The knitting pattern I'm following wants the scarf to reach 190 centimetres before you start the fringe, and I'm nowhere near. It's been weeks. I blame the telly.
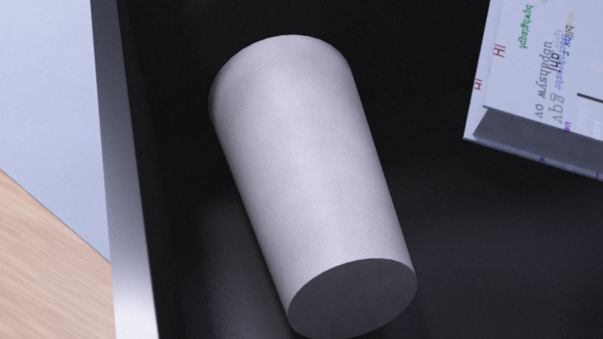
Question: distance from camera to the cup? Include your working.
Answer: Physical span ≈ 5.3 cm
Endpoints: (246, 209), (380, 164)
Span in the image = √((380 − 246)² + (209 − 164)²) = 141 px
Focal length ≈ 720 px
Depth = focal length × physical span ÷ span in the image = 720 × 5.3 ÷ 141 = 27.1 cm
